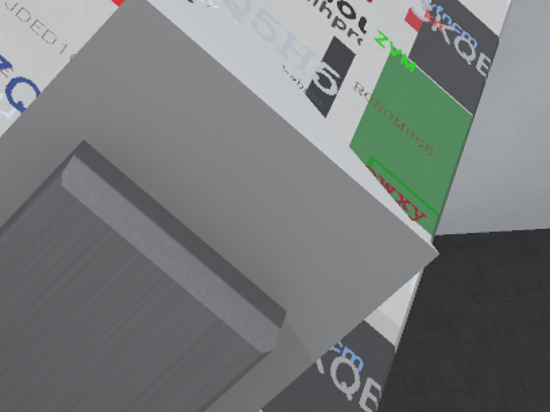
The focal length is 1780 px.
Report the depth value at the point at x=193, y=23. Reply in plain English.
13.2 cm.
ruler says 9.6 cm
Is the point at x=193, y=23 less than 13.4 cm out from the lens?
yep
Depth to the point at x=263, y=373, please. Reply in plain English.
Depth: 9.5 cm.
